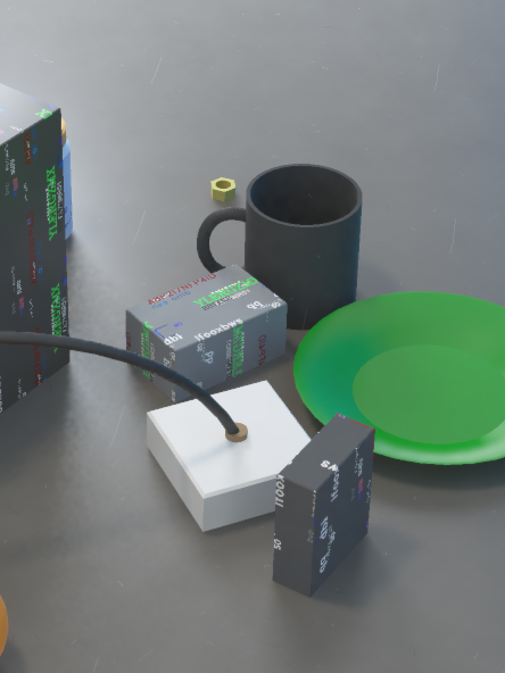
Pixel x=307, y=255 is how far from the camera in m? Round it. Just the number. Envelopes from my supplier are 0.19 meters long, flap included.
1.6
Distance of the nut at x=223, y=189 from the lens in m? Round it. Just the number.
1.7
